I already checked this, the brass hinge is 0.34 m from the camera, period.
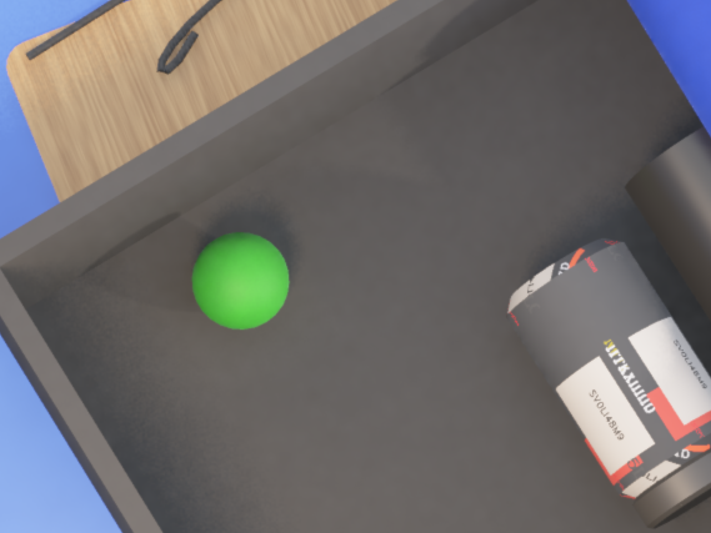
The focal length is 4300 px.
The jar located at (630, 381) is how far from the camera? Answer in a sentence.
Measured from the camera, the jar located at (630, 381) is 1.85 m away.
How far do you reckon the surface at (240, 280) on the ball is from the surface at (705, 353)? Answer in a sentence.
The distance from the surface at (240, 280) on the ball to the surface at (705, 353) is 0.21 m.
